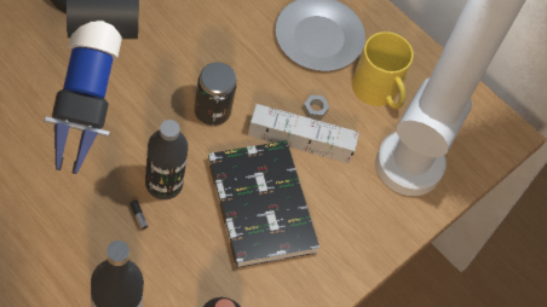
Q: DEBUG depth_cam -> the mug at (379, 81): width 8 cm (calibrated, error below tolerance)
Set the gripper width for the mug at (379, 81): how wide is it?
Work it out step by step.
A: Real size ≈ 8.0 cm (given)
Answer: 8.0 cm
